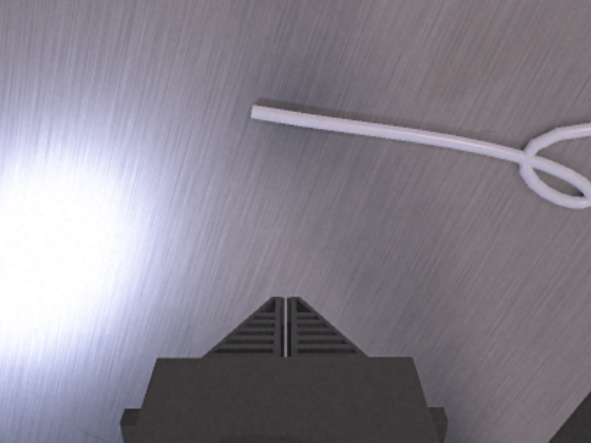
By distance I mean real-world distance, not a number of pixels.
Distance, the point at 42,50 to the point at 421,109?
approx. 16.8cm
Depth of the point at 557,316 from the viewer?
approx. 30.6cm
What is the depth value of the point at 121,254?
approx. 28.8cm
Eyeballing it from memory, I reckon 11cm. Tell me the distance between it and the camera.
approx. 28.8cm
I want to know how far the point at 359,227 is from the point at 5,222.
approx. 17.9cm
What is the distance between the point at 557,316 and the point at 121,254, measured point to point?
approx. 24cm
